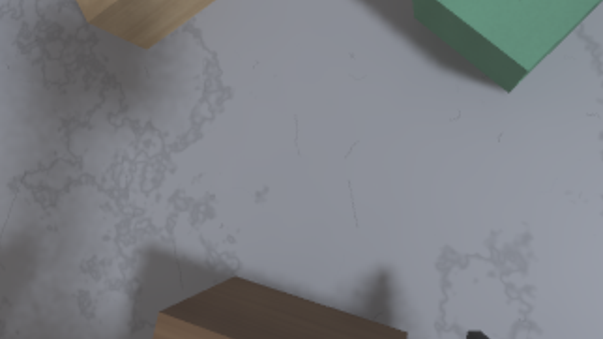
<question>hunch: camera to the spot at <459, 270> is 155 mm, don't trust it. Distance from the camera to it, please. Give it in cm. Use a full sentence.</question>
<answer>The depth of the spot at <459, 270> is 15cm.</answer>
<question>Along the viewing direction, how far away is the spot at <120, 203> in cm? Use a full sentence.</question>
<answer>Along the camera's viewing axis, the spot at <120, 203> is 17.1cm out.</answer>
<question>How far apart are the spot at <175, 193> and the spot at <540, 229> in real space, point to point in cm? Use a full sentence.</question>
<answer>A string stretched from the spot at <175, 193> to the spot at <540, 229> would measure 9.7cm.</answer>
